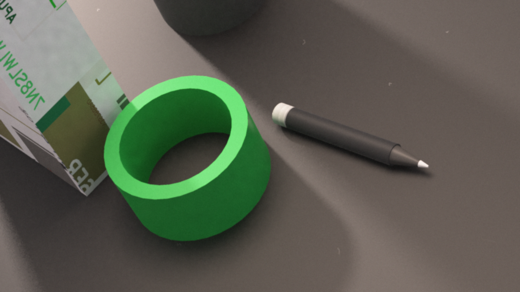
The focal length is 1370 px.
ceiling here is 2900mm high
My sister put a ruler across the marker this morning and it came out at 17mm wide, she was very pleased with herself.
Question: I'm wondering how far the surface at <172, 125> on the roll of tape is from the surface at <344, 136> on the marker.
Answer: 146mm.

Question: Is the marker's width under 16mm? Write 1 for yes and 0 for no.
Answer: 0

